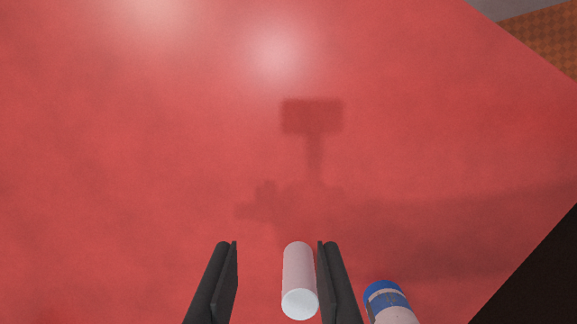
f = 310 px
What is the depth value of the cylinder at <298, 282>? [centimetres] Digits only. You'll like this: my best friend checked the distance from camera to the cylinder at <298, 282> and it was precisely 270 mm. 27
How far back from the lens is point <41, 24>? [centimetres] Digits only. 28.8
